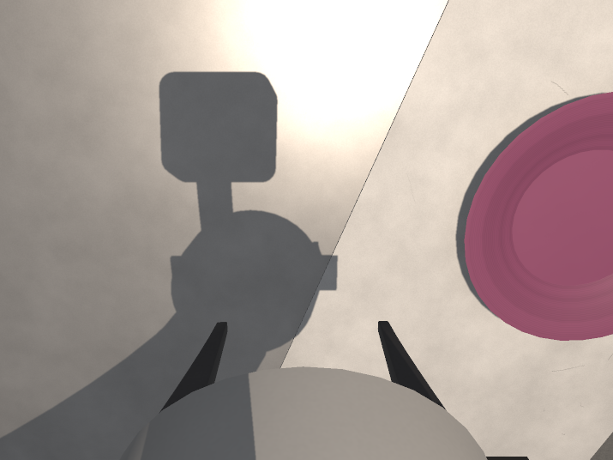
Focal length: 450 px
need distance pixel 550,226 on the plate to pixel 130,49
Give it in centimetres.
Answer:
31 cm.
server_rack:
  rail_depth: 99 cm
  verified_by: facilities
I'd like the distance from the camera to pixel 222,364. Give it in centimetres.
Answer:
37 cm.
